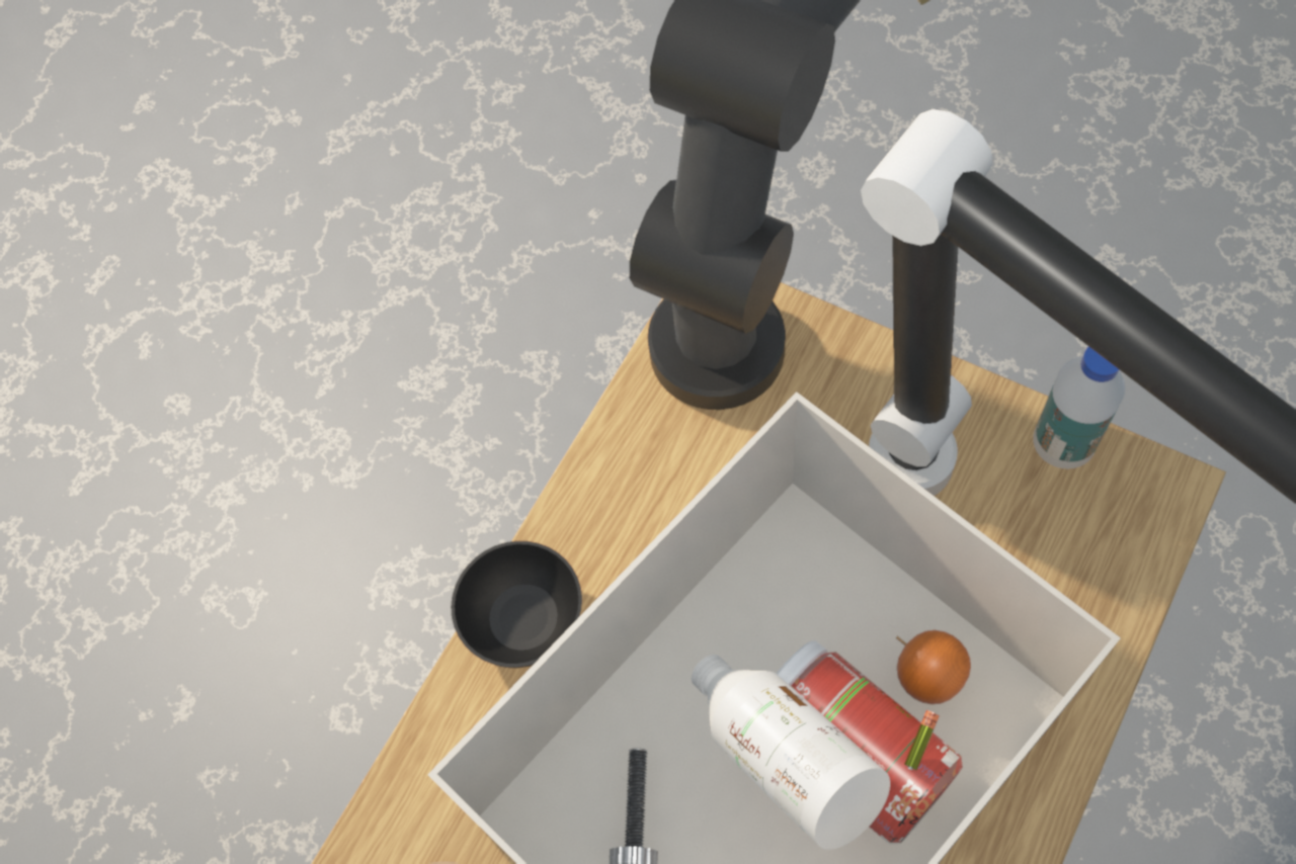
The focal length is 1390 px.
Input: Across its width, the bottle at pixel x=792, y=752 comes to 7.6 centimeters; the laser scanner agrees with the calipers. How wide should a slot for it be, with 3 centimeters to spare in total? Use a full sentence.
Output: That comes to 10.6 centimeters.
